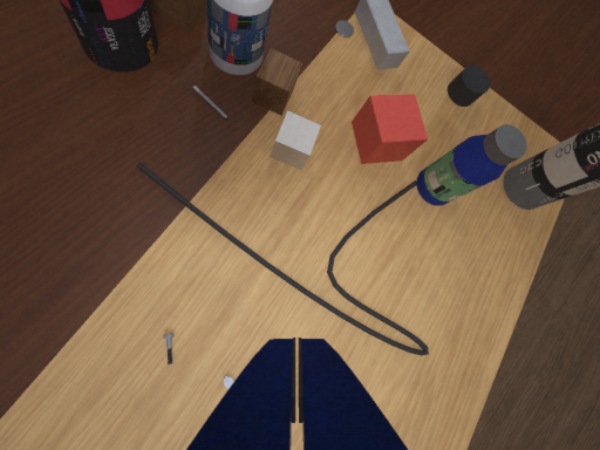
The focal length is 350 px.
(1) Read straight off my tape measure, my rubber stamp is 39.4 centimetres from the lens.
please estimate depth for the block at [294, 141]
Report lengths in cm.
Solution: 31.2 cm, roughly.
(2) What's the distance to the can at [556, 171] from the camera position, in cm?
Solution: The camera is 33.2 cm from the can at [556, 171].
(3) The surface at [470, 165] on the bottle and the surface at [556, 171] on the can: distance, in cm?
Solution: Somewhere around 10.5 cm.
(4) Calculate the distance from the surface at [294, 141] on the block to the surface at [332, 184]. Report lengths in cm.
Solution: About 6.2 cm.
